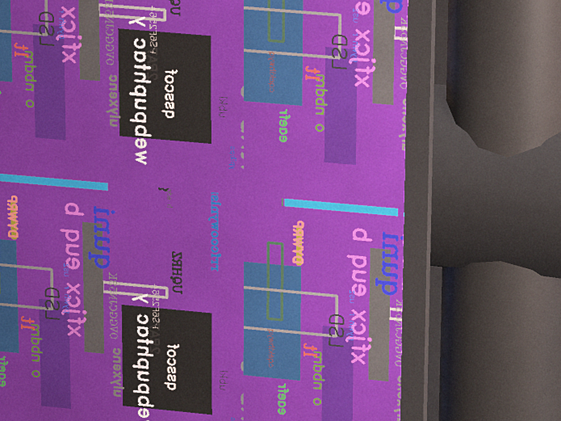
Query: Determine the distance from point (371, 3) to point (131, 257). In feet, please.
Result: 0.5 feet.
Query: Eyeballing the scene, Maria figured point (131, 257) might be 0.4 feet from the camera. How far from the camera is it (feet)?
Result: 4.6 feet.
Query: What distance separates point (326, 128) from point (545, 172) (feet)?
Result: 0.9 feet.
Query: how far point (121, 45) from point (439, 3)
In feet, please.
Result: 3.6 feet.
